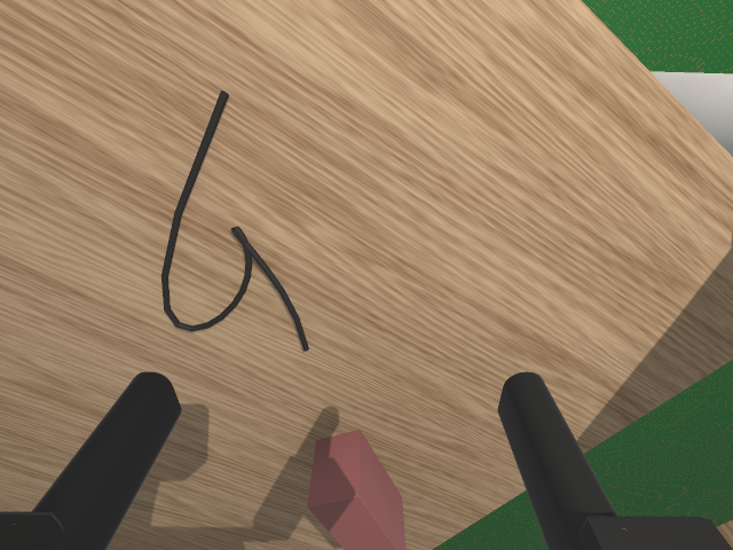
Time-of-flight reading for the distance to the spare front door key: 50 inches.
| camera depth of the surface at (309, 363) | 10.3 inches |
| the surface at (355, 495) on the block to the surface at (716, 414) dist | 84 inches |
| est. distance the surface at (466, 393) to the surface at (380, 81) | 8.7 inches |
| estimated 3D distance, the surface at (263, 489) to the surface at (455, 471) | 7 inches |
